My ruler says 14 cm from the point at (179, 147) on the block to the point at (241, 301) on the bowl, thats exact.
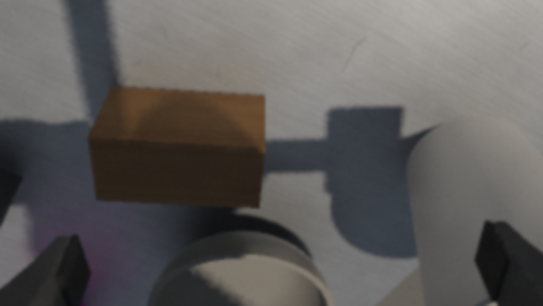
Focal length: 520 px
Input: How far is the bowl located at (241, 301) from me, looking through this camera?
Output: 29.8 cm
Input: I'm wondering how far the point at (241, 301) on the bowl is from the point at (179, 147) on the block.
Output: 14 cm
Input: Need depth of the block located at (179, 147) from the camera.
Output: 18.8 cm
